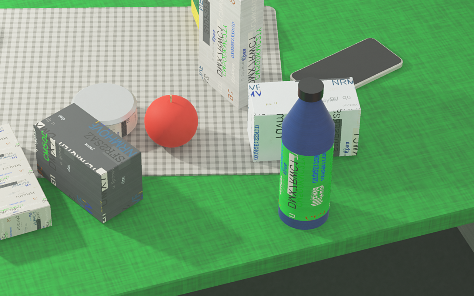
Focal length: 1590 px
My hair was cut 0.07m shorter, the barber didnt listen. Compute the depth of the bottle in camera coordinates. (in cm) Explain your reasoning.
Physical size ≈ 6.2 cm
Edge pixels: (280, 152), (333, 154)
Size in pixels = √((333 - 280)² + (154 - 152)²) = 53 px
Distance from the camera = focal length × physical size / size in pixels = 1590 × 6.2 / 53 = 186.0 cm
